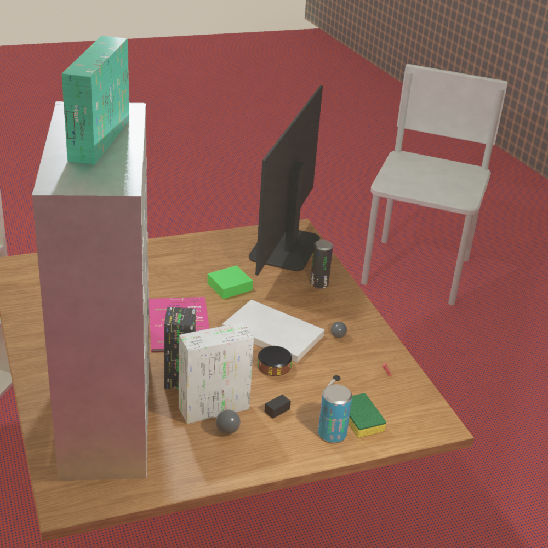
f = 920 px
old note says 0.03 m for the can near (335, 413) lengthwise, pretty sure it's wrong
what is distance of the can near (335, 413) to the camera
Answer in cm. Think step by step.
Real span ≈ 13.3 cm
Endpoints: (331, 442), (338, 384)
Span in the image = √((338 - 331)² + (442 - 384)²) = 58 px
Distance from the camera = focal length × real span / span in the image = 920 × 13.3 / 58 = 211.0 cm
